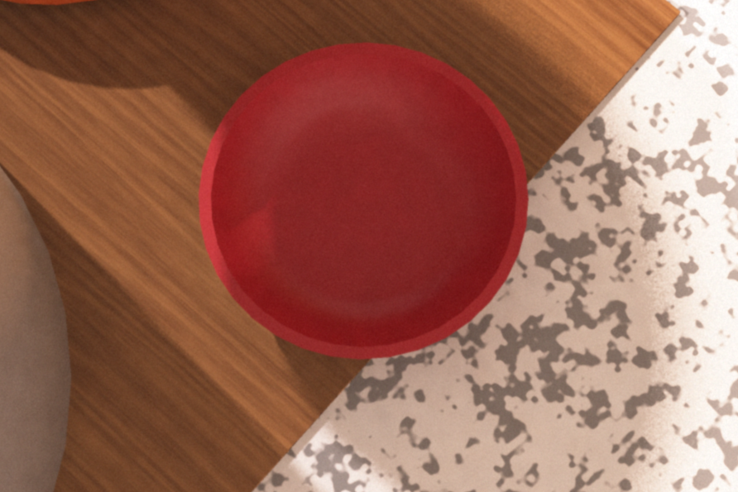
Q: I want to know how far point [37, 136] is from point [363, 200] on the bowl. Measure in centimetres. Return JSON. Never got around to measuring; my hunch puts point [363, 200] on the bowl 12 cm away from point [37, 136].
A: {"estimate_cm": 8.7}
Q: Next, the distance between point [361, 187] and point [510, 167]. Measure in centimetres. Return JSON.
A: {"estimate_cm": 4}
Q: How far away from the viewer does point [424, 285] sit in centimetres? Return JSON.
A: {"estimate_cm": 37.1}
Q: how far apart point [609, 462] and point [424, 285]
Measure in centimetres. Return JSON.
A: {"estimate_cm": 6.3}
